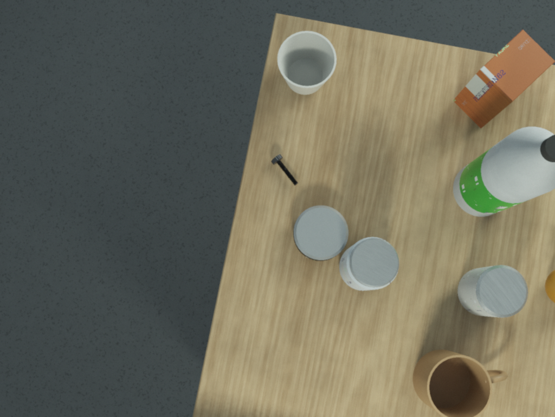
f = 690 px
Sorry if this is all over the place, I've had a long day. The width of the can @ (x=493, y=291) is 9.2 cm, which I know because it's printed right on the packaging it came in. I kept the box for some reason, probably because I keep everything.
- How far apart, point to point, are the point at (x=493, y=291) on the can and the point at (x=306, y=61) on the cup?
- about 61.4 cm
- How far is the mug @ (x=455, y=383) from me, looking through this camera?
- about 138.6 cm
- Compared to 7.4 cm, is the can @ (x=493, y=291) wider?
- yes
